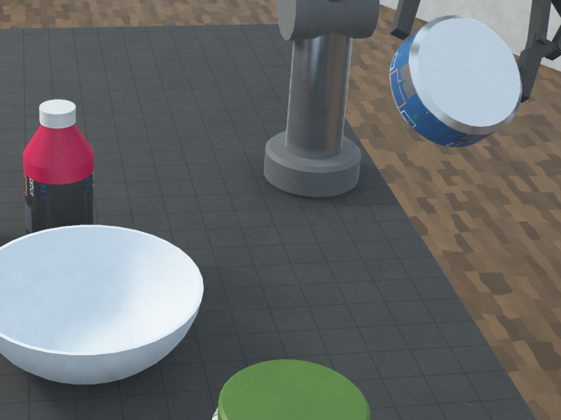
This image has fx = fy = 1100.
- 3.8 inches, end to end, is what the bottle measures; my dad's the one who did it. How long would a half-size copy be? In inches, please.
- 1.9 inches
